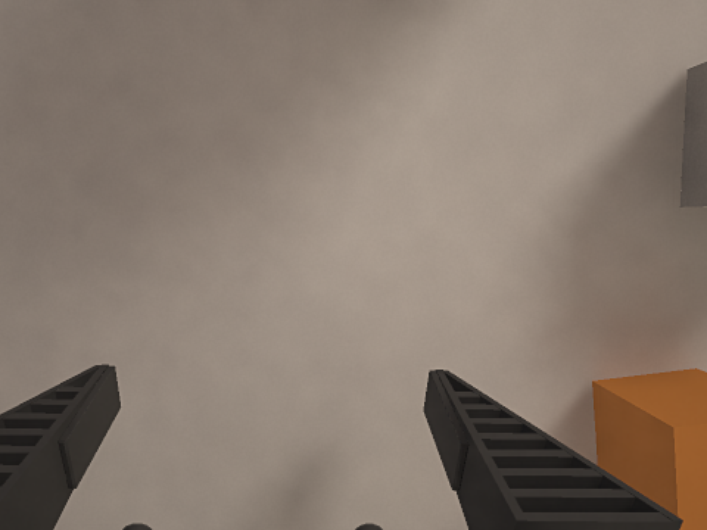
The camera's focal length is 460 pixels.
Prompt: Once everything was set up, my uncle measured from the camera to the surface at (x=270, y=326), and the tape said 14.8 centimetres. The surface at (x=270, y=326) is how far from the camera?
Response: 14.8 centimetres

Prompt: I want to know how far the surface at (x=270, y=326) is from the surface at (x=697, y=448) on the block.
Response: About 12 centimetres

